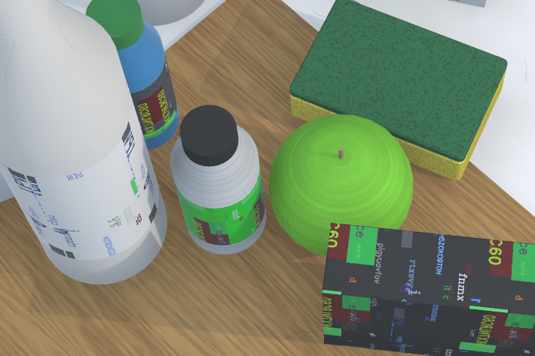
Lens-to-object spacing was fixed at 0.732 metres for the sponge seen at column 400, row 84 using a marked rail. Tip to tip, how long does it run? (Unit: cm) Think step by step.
Distance from the camera: about 73.2 cm (your figure)
Edges: (309, 51), (486, 122)
Span in pixels = sqrt((486 - 309)^2 + (122 - 51)^2) = 191 px
Focal length: about 1330 px
Real span = distance from the camera * span in pixels / focal length = 73.2 * 191 / 1330 = 10.5 cm
